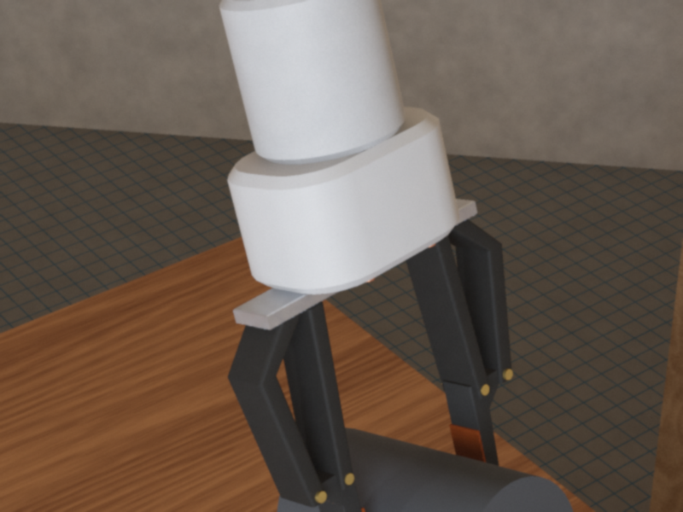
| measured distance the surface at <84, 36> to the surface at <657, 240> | 109.7 centimeters |
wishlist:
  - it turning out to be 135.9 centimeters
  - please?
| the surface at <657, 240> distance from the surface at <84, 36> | 109.7 centimeters |
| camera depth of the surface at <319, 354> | 66.1 centimeters |
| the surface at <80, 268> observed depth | 293.2 centimeters |
